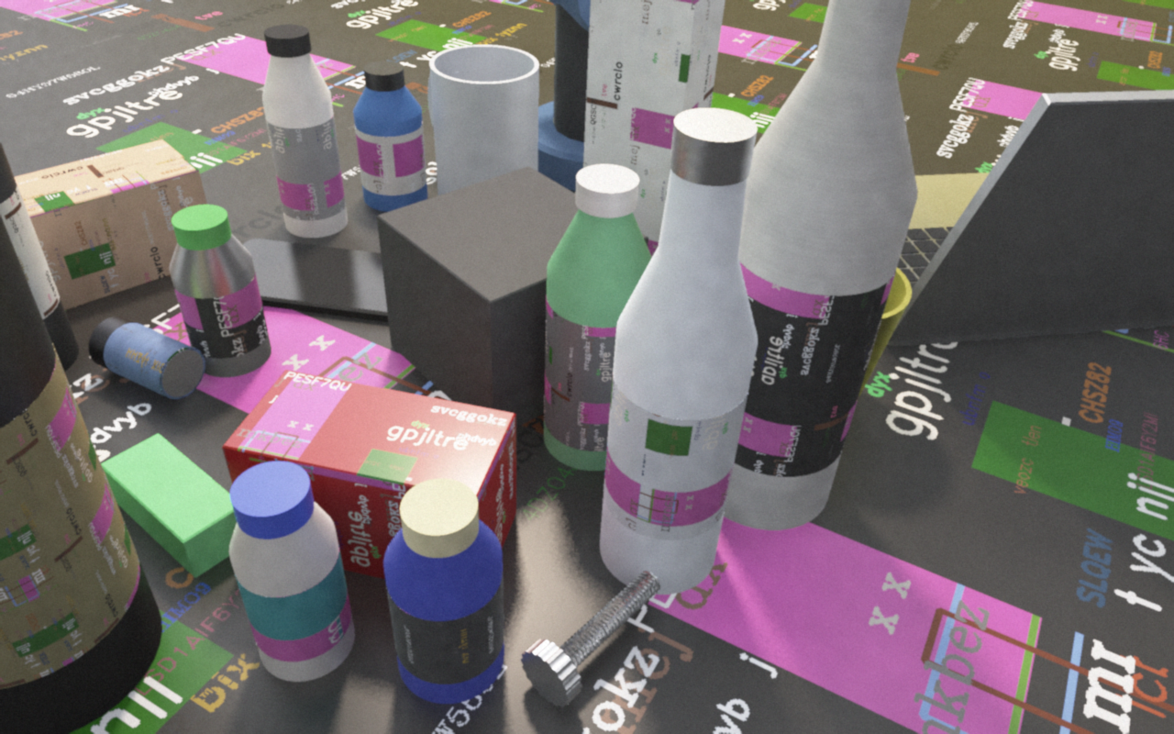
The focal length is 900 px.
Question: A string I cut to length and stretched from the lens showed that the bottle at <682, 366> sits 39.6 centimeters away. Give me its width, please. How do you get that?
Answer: Depth = 39.6 cm (your figure)
Opposite edges: (615, 337), (753, 363)
Apparent span = sqrt((753 - 615)^2 + (363 - 337)^2) = 140 px
Actual span = depth * apparent span / focal length = 39.6 * 140 / 900 = 6.2 cm
